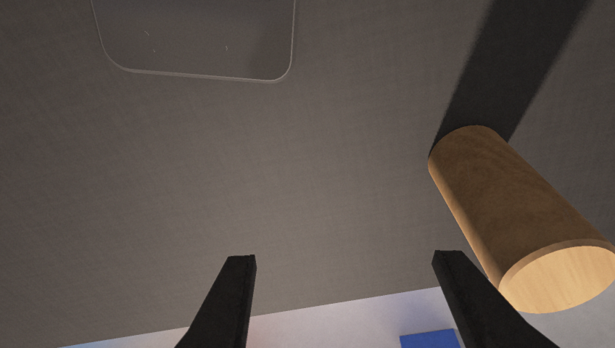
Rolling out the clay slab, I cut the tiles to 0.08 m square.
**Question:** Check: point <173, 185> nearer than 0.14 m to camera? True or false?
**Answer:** False

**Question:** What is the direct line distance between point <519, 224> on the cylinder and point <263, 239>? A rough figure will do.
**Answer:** It's about 0.13 m.

